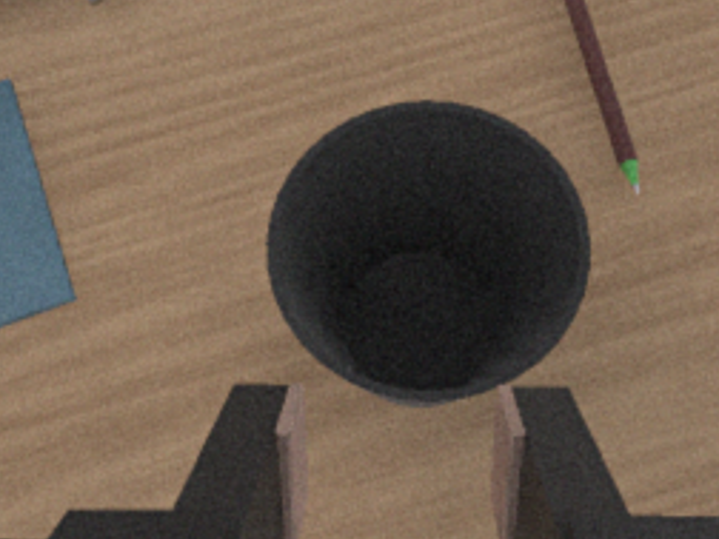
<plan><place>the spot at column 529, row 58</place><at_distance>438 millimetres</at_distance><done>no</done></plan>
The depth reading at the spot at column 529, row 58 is 329 millimetres.
